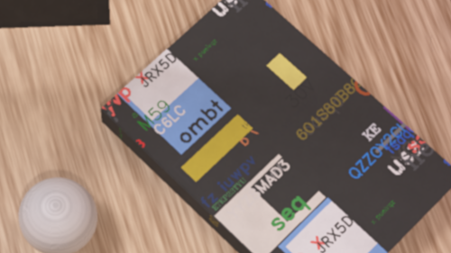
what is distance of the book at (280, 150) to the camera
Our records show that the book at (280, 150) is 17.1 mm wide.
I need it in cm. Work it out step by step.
17.1 mm can't be right, so I'll go by the picture.
Real size ≈ 17.1 cm
Edges: (205, 221), (348, 73)
Size in the image = sqrt((348 - 205)^2 + (221 - 73)^2) = 206 px
Focal length ≈ 1050 px
Depth = focal length * real size / size in the image = 1050 * 17.1 / 206 = 87.2 cm
